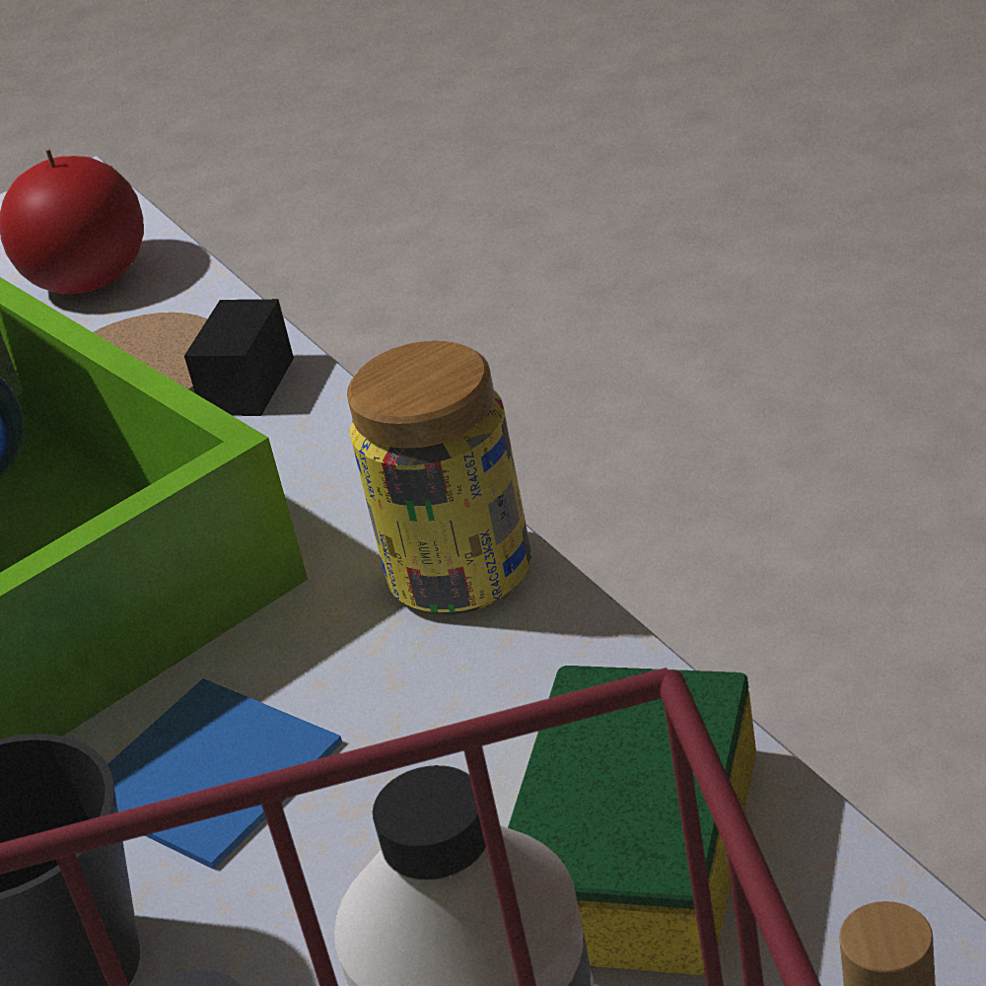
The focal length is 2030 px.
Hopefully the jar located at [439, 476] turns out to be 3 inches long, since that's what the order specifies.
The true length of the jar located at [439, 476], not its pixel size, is 4 inches.
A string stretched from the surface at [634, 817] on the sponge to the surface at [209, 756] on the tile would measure 8 inches.
